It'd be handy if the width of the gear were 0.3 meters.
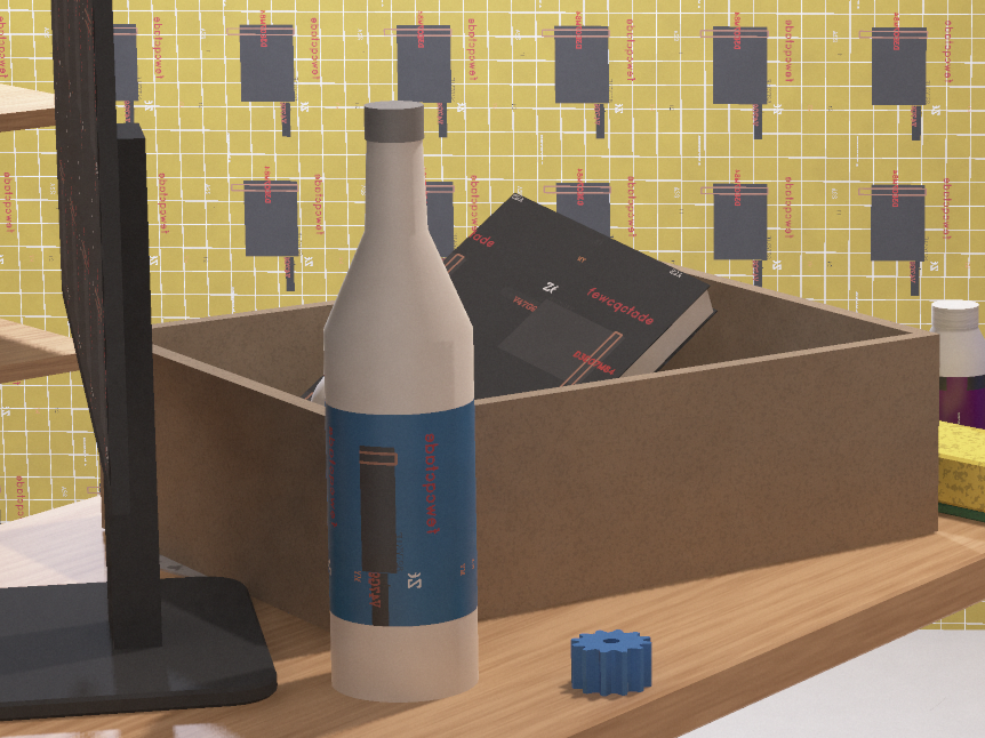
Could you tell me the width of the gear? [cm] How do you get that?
Depth: about 192.5 cm
Endpoints: (571, 662), (651, 662)
Size in pixels = 651 - 571 = 80 px
Focal length: about 3750 px
True size = depth * size in pixels / focal length = 192.5 * 80 / 3750 = 4.1 cm
